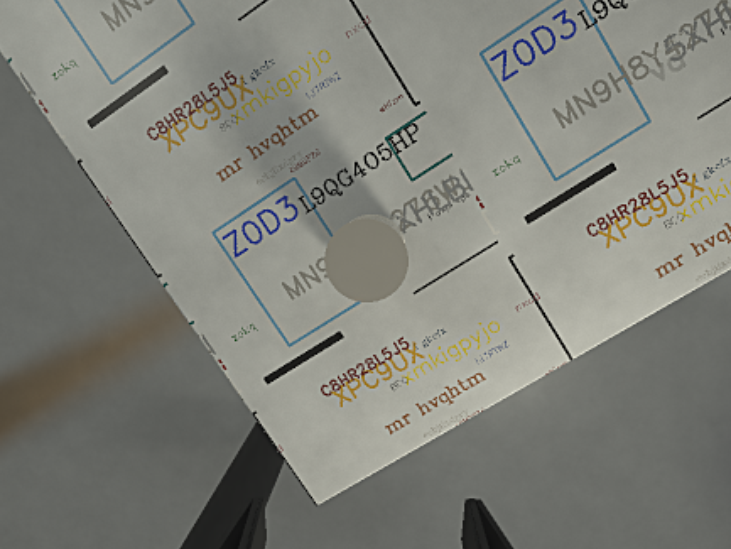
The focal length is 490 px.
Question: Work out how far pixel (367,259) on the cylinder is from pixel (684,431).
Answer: About 1088 millimeters

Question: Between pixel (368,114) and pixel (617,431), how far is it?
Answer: About 1011 millimeters

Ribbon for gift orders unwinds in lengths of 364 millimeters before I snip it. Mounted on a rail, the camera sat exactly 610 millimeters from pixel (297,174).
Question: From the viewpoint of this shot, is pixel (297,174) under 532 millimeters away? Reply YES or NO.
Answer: NO

